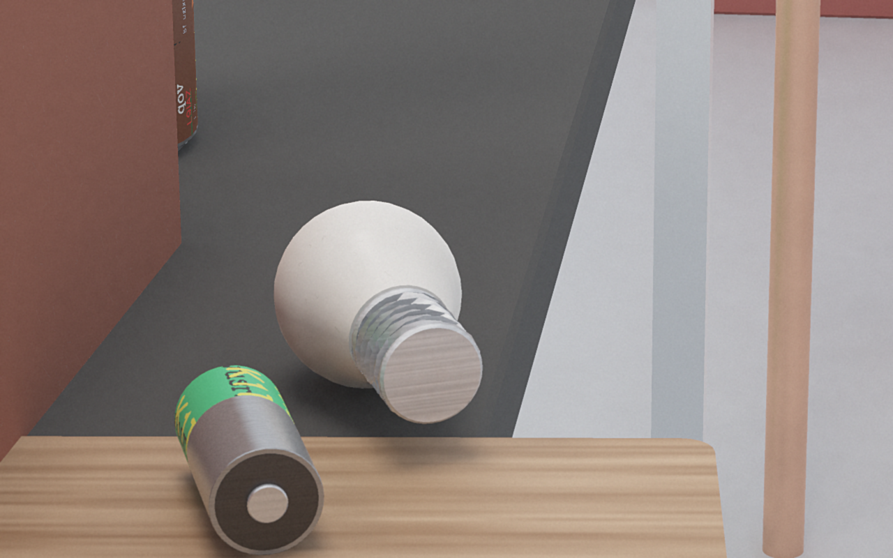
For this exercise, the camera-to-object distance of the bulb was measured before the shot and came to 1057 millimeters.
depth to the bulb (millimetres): 1057
